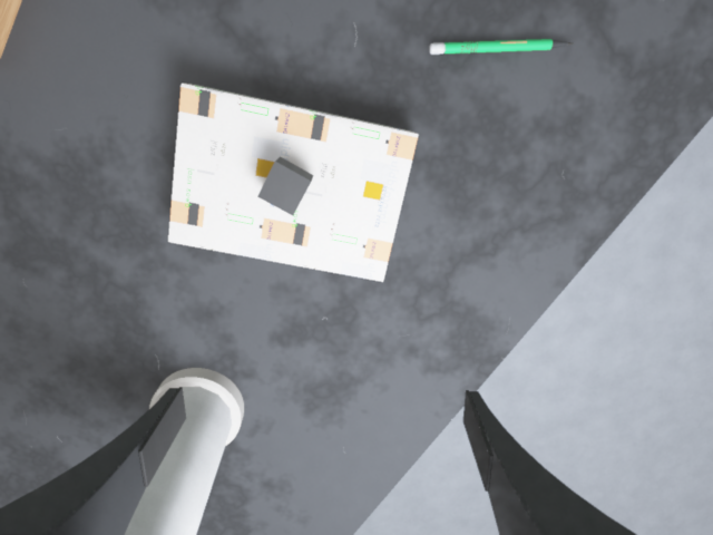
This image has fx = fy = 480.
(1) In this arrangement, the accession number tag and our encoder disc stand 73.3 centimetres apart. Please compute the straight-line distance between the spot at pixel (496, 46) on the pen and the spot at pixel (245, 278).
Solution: 29.1 centimetres.
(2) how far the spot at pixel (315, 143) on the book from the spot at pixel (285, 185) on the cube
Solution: 4.6 centimetres.
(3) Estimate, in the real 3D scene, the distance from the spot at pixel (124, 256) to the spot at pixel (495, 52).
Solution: 36.7 centimetres.
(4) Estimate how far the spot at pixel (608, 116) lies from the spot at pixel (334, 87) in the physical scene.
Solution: 23.4 centimetres.
